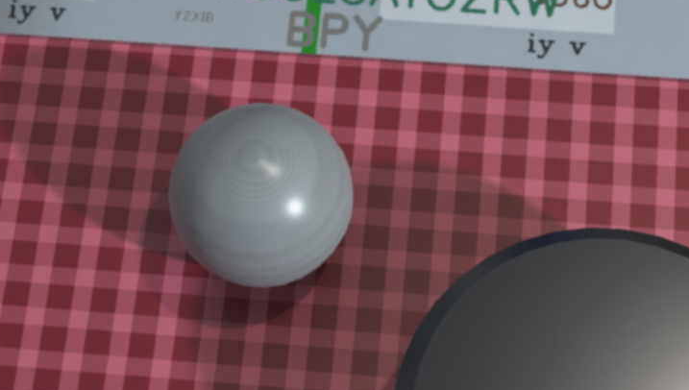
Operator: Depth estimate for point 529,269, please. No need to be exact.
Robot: Close to 15 inches.
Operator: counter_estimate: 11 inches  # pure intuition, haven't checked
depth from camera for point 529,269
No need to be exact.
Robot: 15 inches, roughly.
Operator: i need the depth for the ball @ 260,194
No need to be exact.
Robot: Looks like 15 inches.
